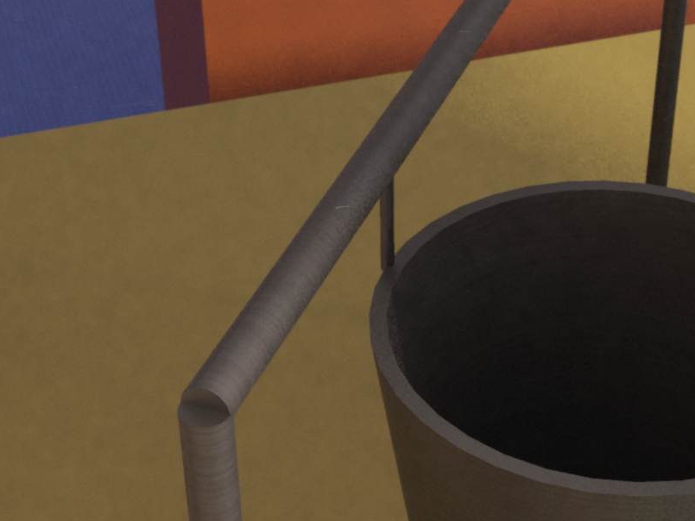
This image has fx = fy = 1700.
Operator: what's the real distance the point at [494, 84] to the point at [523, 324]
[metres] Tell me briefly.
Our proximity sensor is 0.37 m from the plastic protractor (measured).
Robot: About 0.471 m.
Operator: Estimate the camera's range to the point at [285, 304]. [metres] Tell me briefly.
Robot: Estimated at 0.245 m.
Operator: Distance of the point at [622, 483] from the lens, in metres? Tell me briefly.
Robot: Looks like 0.252 m.
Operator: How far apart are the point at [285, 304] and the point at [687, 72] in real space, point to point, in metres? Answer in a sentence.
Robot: I get 0.58 m.
